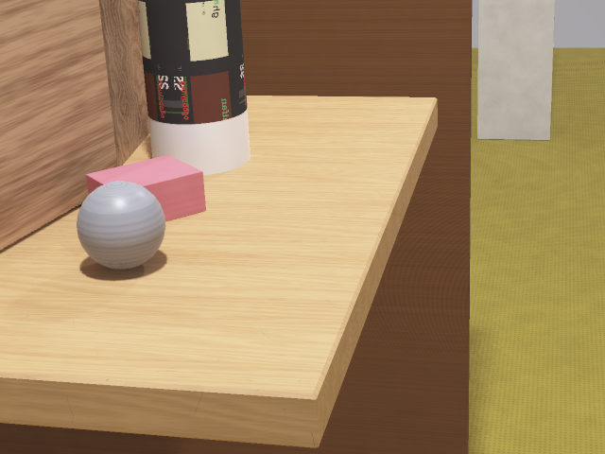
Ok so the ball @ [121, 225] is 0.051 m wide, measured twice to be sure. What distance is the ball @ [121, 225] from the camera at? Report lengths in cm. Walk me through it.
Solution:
True size = 5.1 cm (given)
Endpoints: (77, 225), (164, 225)
Apparent size = 164 - 77 = 87 px
Focal length ≈ 1120 px
Depth = focal length * true size / apparent size = 1120 * 5.1 / 87 = 65.7 cm
